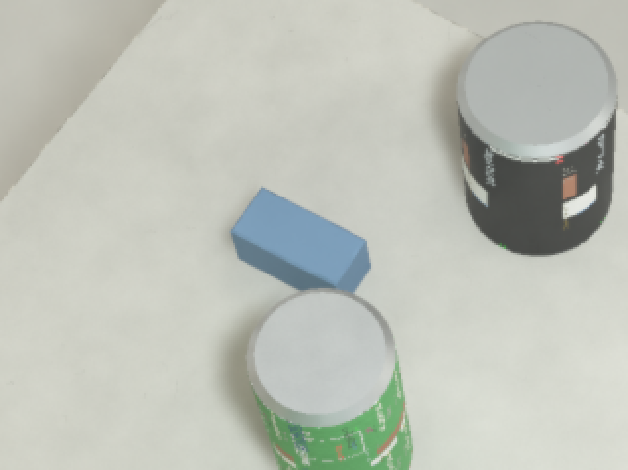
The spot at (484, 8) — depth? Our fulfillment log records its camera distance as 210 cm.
The depth is 210 cm.
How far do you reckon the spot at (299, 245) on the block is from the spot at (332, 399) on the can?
I get 15.2 cm.
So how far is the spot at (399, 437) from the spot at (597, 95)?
18.2 cm
